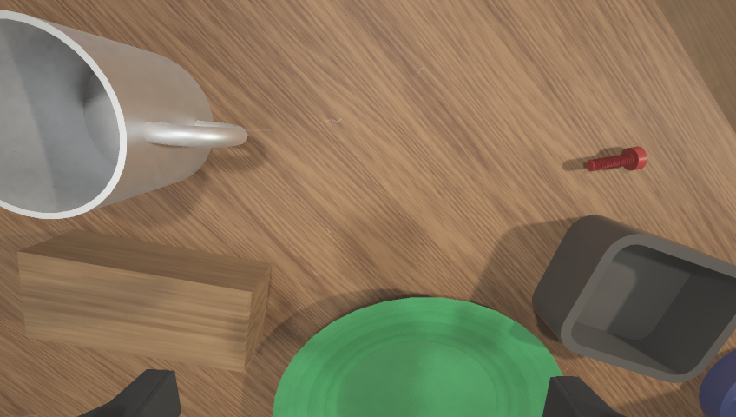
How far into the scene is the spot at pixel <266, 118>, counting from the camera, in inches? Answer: 8.5 in
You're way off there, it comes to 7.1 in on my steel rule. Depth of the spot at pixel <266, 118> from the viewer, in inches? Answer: 7.1 in
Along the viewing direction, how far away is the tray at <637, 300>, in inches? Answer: 8.1 in
